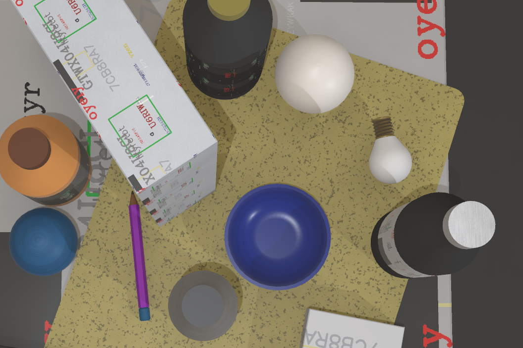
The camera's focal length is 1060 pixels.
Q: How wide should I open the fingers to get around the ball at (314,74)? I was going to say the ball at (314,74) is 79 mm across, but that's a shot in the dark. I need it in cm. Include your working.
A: Distance ~ 87.8 cm
Edge pixels: (286, 101), (342, 45)
Span in the image = sqrt((342 - 286)**2 + (101 - 45)**2) = 79 px
Actual span = distance * span in the image / focal length = 87.8 * 79 / 1060 = 6.5 cm
